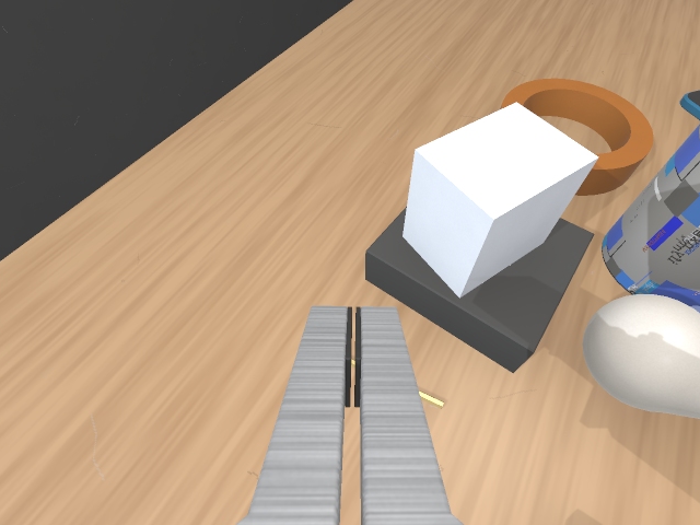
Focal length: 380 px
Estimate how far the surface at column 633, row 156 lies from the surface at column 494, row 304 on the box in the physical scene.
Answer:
About 16.3 centimeters
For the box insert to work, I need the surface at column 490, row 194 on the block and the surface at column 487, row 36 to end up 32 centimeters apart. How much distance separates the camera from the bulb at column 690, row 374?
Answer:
About 14.4 centimeters
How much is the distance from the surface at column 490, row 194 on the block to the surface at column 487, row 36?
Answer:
About 33 centimeters
